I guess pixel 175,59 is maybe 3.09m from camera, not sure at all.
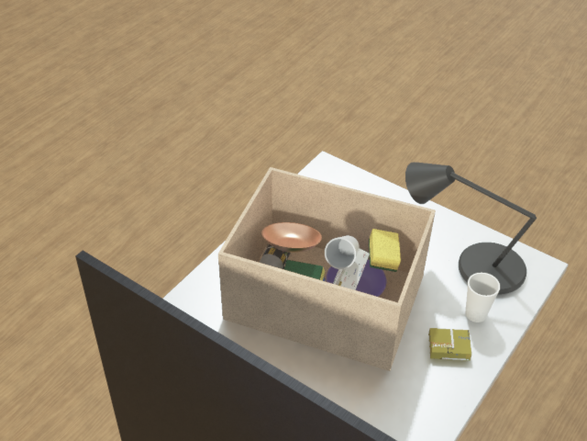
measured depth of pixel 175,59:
4.22m
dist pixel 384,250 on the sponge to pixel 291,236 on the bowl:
0.23m
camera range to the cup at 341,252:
1.85m
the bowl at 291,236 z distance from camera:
1.93m
